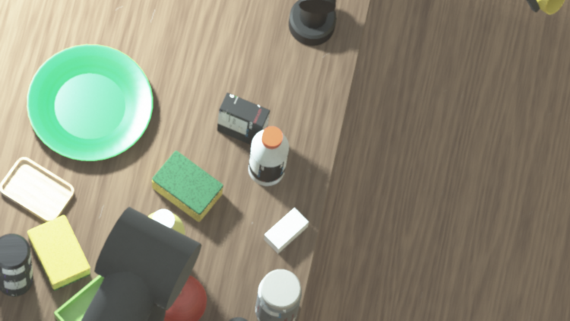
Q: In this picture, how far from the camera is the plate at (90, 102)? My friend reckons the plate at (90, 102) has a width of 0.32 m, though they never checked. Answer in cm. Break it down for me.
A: Actual span ≈ 18.2 cm
Edges: (27, 102), (151, 102)
Span in the image = 151 - 27 = 124 px
Focal length ≈ 2400 px
Distance = focal length · actual span / span in the image = 2400 · 18.2 / 124 = 352.3 cm
